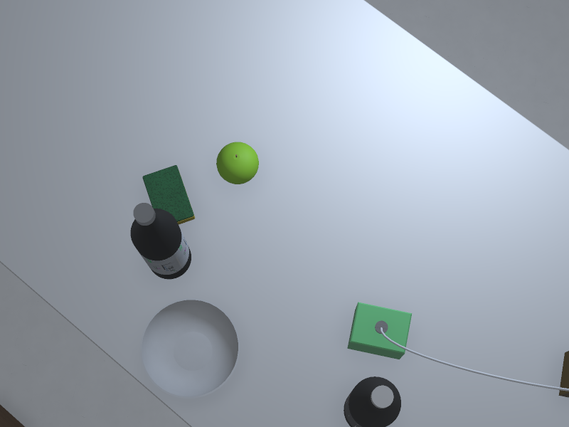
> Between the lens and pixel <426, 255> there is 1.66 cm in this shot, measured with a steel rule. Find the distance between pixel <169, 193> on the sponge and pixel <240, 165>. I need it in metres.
Approx. 0.14 meters
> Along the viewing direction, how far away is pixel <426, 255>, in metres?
1.66 cm can't be right. It looks like about 1.66 meters.
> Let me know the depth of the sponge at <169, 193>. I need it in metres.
Approx. 1.67 meters
